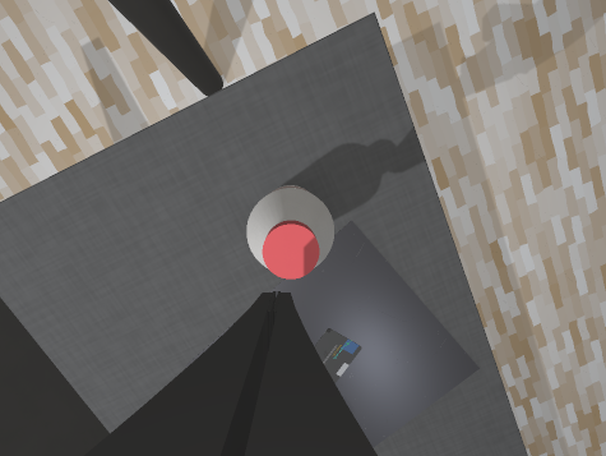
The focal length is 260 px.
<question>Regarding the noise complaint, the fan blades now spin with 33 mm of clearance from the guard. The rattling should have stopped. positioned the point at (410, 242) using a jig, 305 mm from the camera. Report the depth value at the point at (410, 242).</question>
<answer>305 mm</answer>
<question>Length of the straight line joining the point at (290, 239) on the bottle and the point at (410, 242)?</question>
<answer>219 mm</answer>
